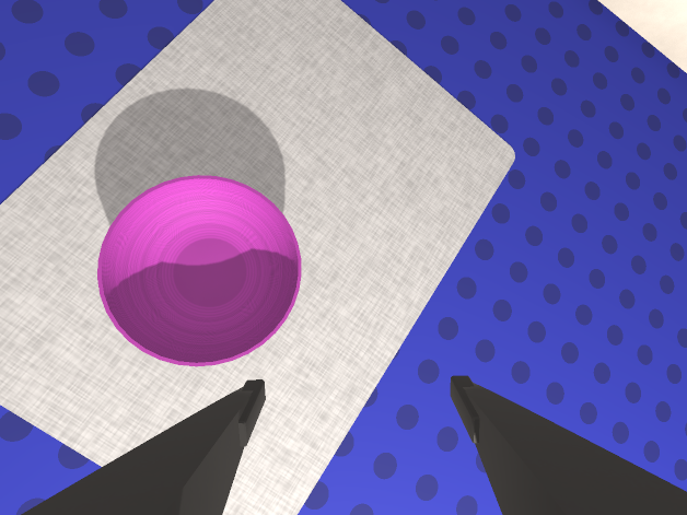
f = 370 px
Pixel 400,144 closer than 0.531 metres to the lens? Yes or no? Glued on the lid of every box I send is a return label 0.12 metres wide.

yes

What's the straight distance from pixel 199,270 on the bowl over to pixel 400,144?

~0.257 metres

